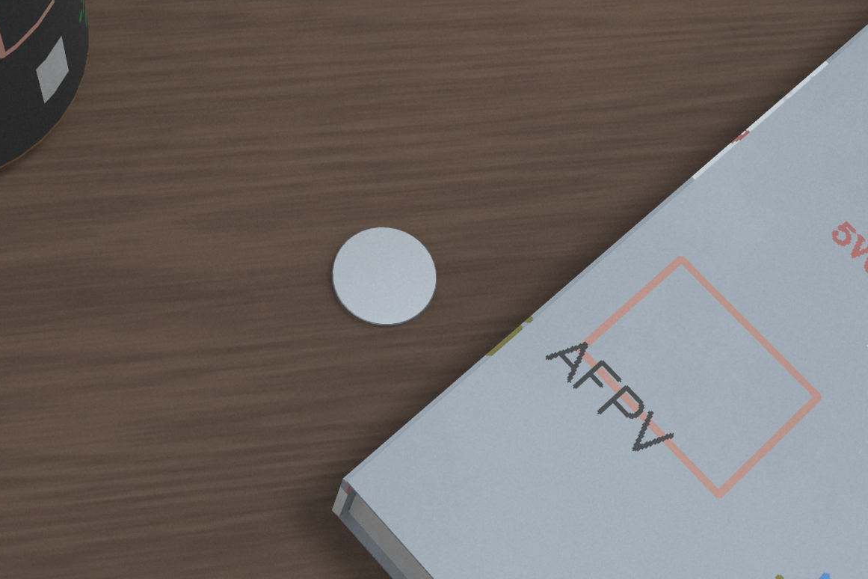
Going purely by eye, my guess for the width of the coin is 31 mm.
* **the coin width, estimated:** 21 mm
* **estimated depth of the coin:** 286 mm
